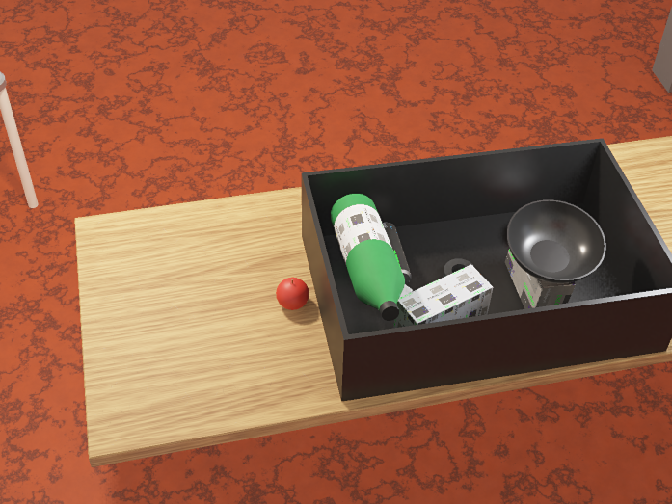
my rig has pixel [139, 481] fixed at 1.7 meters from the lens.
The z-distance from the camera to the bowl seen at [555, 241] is 1.33 meters.
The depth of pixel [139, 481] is 1.7 meters.
